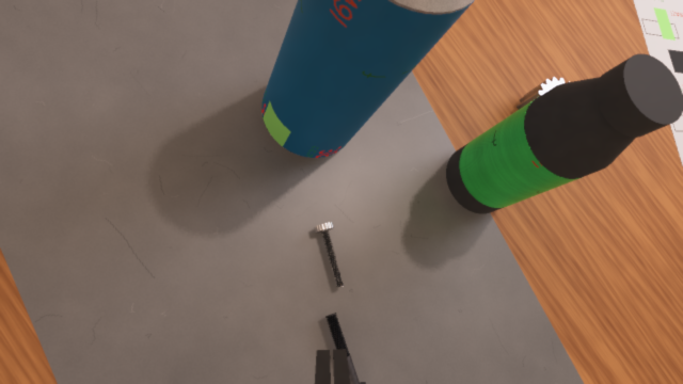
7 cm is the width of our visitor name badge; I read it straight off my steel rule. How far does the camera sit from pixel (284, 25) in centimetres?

27.3 cm, roughly.

